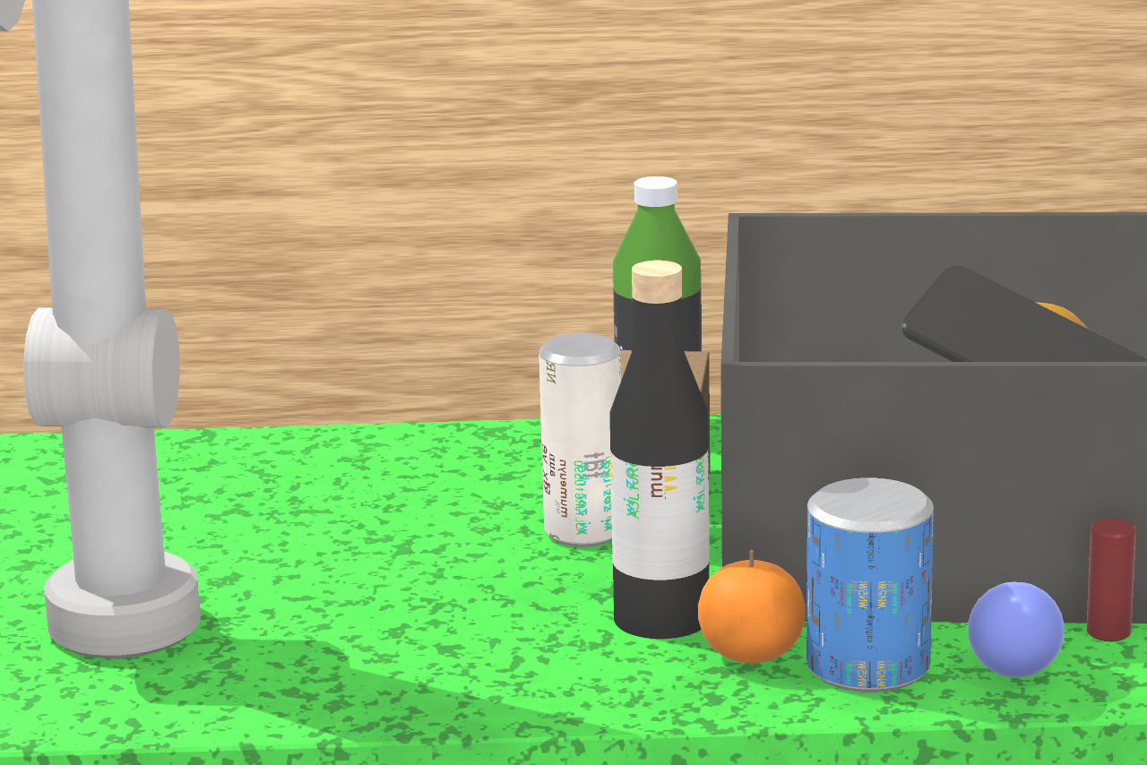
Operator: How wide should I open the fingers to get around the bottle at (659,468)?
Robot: about 0.2 feet
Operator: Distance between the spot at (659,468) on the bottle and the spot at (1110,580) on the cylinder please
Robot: about 0.9 feet
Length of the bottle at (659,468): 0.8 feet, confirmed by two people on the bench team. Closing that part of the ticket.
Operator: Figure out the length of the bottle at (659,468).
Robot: 0.8 feet
